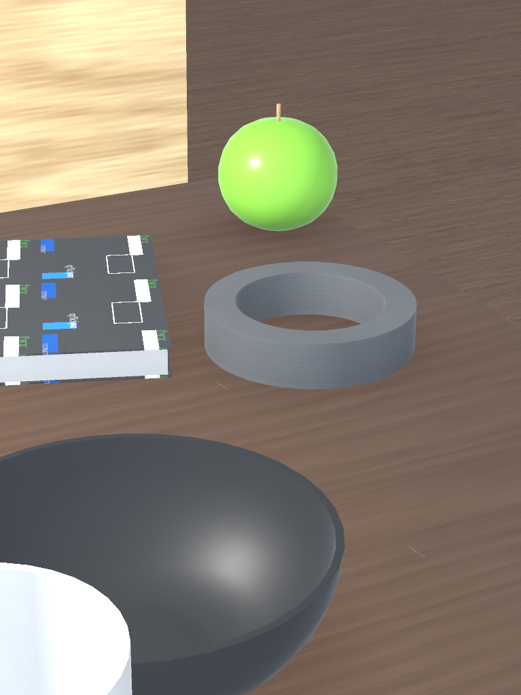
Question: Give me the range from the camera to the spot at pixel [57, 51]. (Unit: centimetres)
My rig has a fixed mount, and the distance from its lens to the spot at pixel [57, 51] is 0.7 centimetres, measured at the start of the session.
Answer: It looks closer to 113.8 centimetres, so I'd double-check that 0.7 centimetres.

